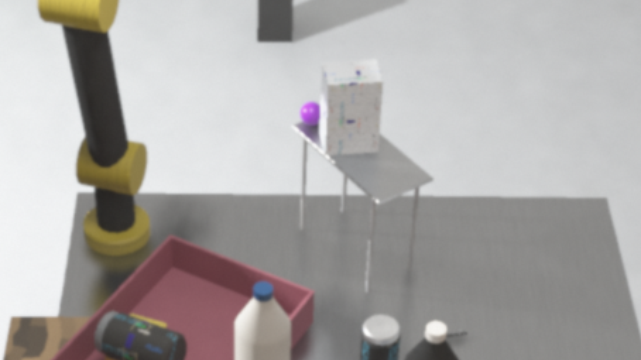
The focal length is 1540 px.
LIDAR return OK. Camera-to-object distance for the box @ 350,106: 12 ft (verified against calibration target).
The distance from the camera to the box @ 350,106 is 12 ft.
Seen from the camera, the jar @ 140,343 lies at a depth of 11 ft.
